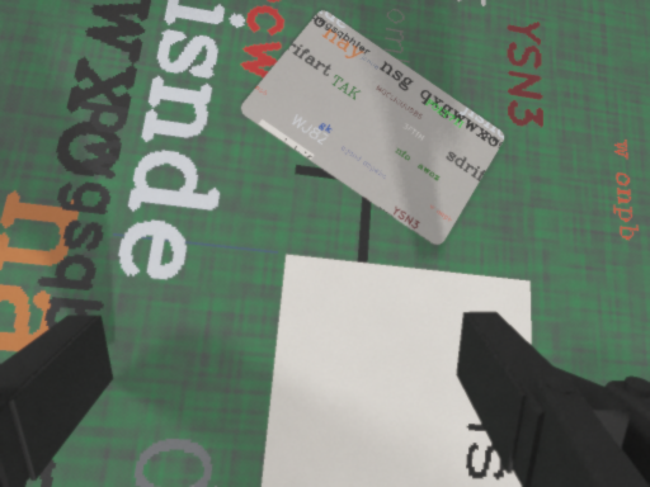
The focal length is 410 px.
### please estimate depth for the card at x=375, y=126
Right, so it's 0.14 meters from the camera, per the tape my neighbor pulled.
From what you told me, 0.14 meters.

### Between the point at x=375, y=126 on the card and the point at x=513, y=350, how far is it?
0.085 meters

